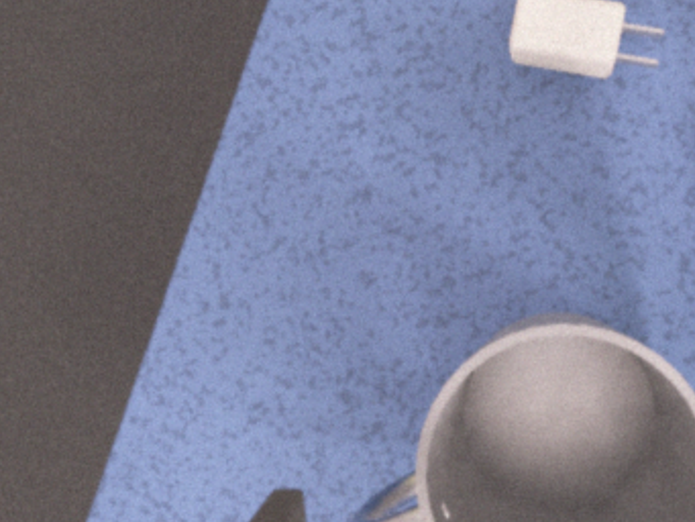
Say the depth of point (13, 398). Roughly 112.3 centimeters from the viewpoint.
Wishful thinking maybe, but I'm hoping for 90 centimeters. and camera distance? Around 112.3 centimeters.
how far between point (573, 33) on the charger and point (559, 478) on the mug That's roughly 18.2 centimeters.
